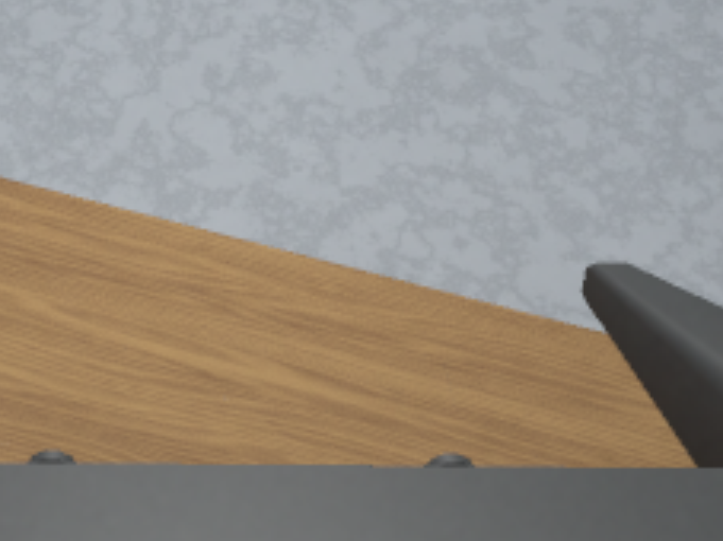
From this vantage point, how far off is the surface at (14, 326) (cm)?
48.9 centimetres.
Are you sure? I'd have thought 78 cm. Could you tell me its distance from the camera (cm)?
48.9 centimetres.
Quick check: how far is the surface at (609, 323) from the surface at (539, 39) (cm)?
154.9 centimetres.
